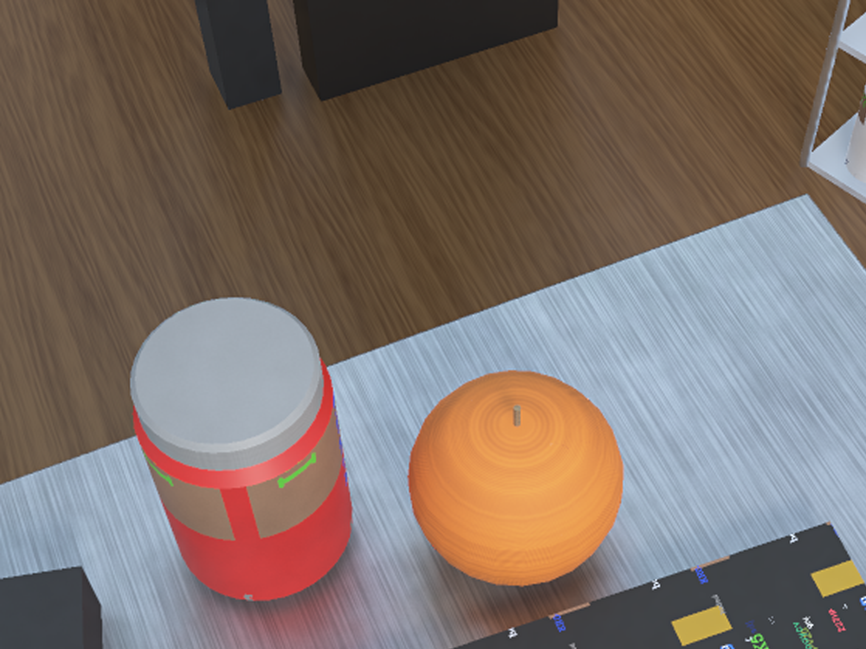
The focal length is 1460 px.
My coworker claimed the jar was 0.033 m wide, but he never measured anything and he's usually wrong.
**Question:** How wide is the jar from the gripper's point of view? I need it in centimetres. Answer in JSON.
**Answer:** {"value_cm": 6.4}

